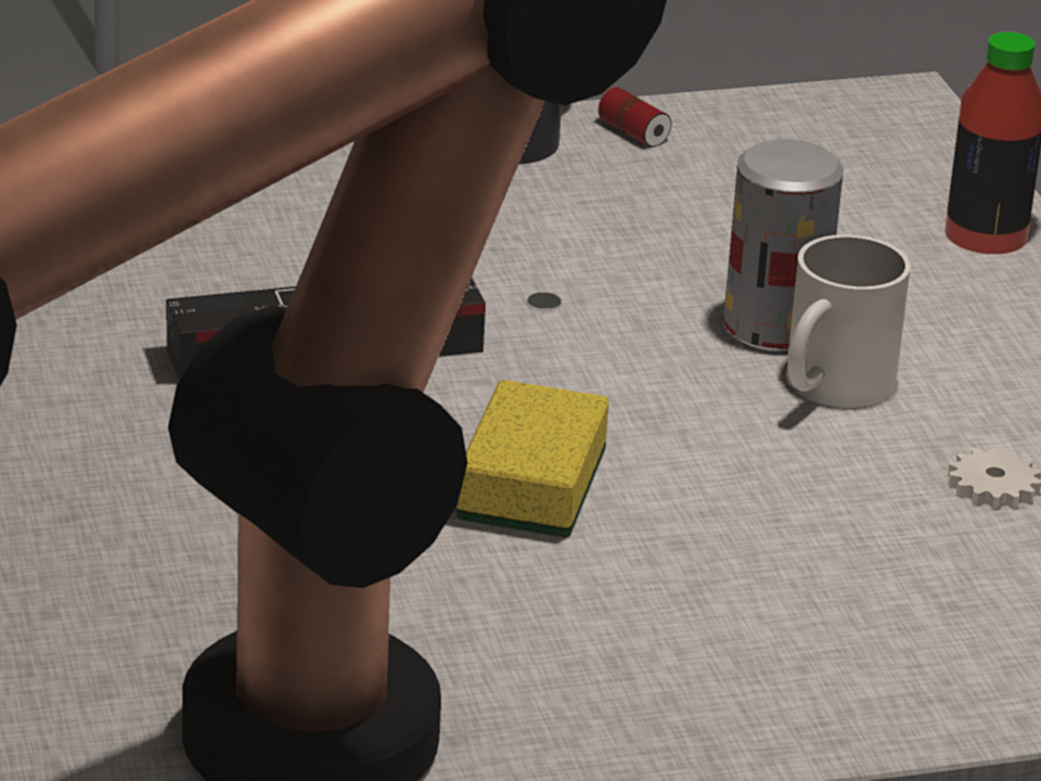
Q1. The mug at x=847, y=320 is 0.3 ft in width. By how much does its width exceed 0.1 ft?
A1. 0.2 ft

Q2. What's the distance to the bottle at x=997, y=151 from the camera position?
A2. 10.3 ft

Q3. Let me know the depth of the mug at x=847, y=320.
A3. 9.5 ft

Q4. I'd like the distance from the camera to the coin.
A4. 10.1 ft

